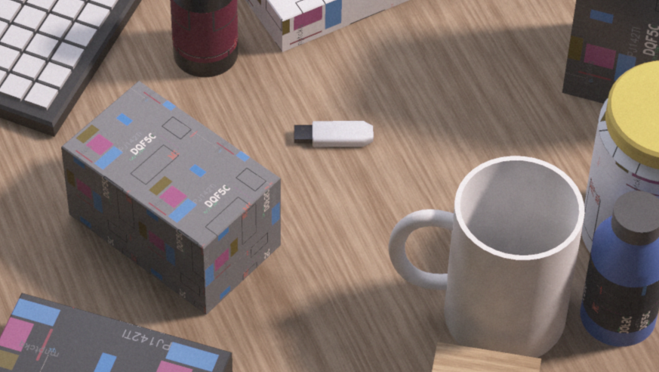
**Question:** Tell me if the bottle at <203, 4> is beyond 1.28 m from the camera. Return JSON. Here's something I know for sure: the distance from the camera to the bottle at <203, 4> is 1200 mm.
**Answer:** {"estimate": false}

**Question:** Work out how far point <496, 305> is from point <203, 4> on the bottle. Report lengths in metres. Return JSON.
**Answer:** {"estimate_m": 0.23}

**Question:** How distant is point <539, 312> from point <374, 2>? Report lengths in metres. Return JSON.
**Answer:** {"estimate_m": 0.24}

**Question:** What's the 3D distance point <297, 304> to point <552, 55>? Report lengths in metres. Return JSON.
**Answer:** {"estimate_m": 0.22}

